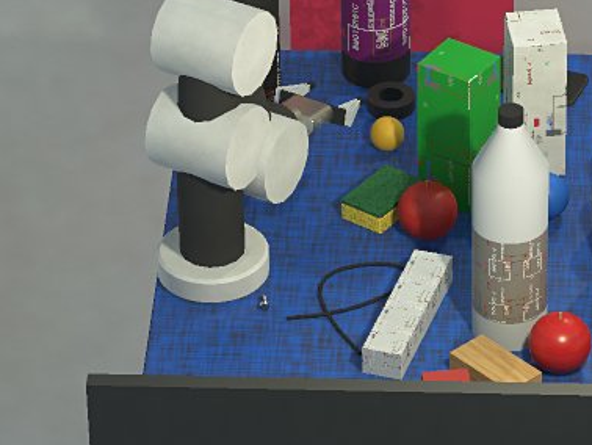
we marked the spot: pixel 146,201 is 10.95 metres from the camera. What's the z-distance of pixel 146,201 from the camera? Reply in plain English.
10.95 metres.
